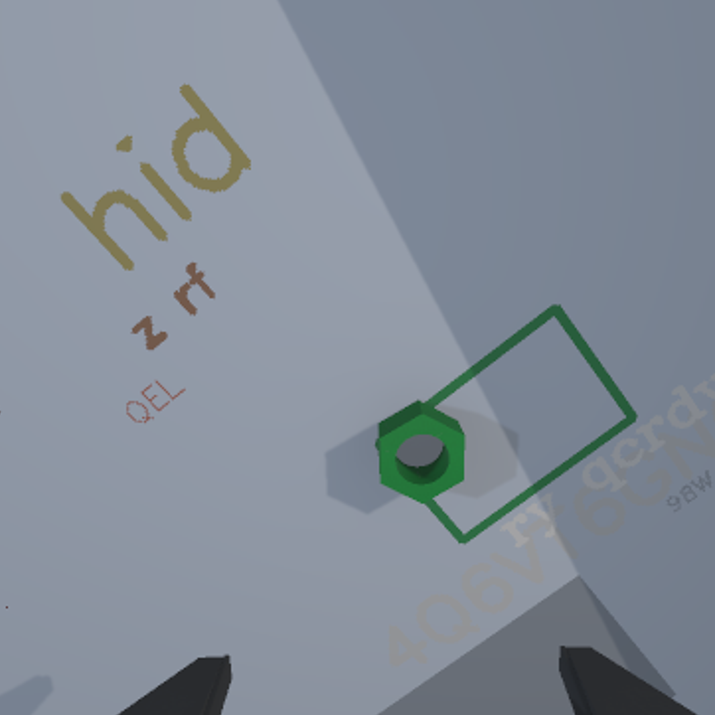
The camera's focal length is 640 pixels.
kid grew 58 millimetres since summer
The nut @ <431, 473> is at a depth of 198 millimetres.
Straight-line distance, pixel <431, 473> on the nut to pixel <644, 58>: 134 millimetres.
